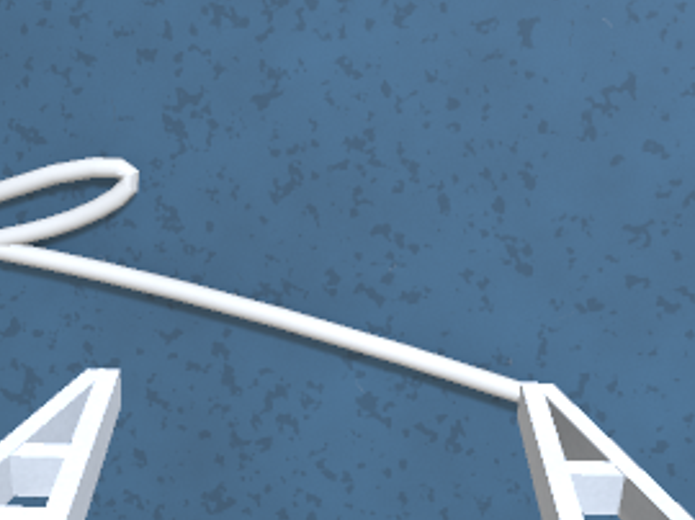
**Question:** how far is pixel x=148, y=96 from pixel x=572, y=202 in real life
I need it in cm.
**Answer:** 14.4

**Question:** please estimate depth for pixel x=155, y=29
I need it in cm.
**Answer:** 37.2

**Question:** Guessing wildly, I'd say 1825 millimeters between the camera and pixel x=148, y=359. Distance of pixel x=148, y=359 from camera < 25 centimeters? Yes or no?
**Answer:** No

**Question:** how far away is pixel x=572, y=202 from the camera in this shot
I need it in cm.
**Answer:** 35.8

